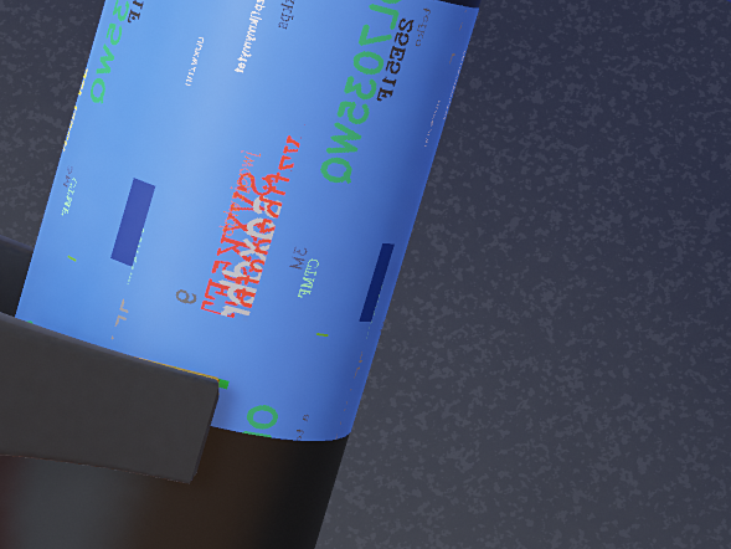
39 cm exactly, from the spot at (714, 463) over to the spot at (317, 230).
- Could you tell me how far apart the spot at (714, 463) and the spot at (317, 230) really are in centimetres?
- 39 cm
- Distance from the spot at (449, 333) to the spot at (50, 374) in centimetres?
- 41.2 cm
